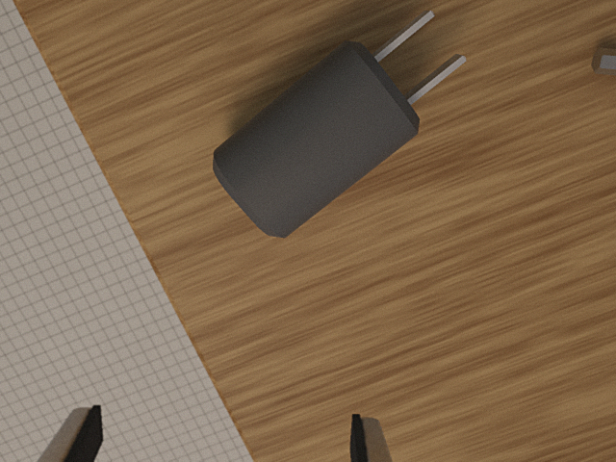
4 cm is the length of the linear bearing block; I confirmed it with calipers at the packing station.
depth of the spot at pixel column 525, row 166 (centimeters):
18
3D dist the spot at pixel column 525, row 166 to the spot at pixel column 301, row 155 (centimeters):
6
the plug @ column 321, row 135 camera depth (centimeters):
15
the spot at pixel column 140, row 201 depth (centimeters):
18
